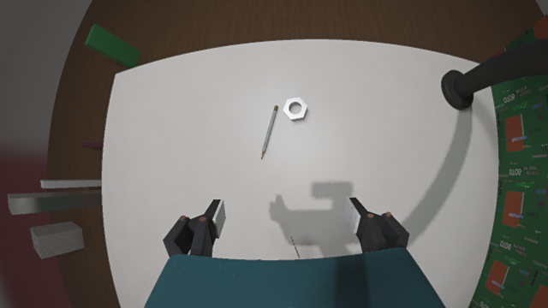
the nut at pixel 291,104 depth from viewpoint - 381mm
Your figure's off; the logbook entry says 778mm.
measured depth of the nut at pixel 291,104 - 778mm
